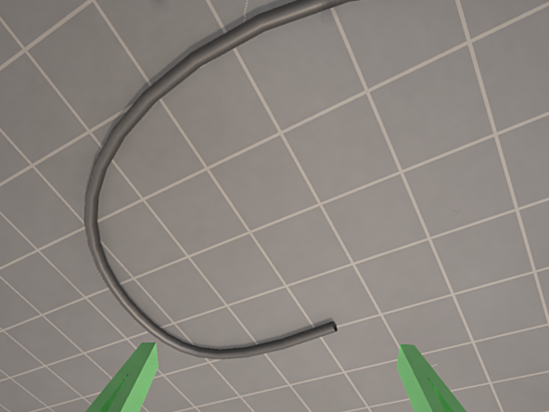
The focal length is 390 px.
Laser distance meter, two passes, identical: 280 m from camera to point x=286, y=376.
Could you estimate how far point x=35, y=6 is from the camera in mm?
about 170 mm
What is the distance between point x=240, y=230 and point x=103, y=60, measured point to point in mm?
about 106 mm
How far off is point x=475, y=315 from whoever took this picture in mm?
about 229 mm
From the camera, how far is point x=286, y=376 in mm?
Roughly 279 mm. The 280 m figure must have the wrong number or unit.
